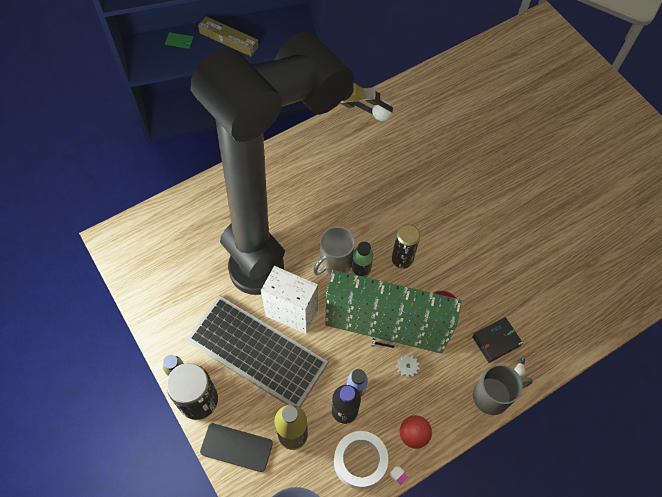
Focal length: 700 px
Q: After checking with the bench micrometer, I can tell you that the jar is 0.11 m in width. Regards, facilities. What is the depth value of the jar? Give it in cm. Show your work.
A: Actual span: about 11.0 cm, as given
Edges: (172, 401), (212, 381)
Apparent span = sqrt((212 - 172)^2 + (401 - 381)^2) = 45 px
Depth = focal length * actual span / apparent span = 700 * 11.0 / 45 = 171.1 cm
